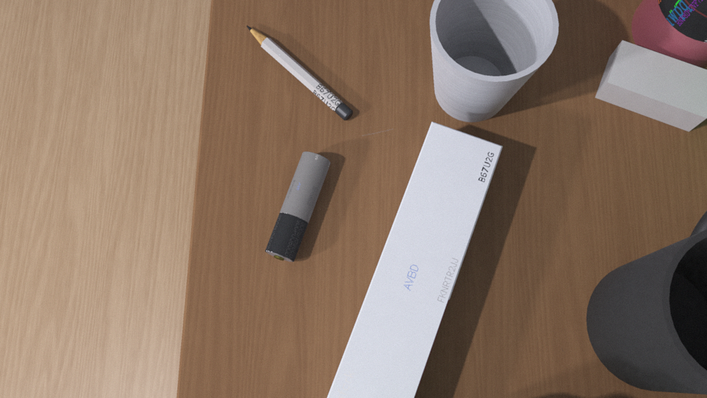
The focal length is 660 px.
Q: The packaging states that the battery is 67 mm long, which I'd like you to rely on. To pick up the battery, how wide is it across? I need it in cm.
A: 1.8 cm
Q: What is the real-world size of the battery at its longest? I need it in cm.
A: 6.7 cm
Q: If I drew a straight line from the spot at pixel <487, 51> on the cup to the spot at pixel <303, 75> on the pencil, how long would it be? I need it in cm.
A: 11.8 cm
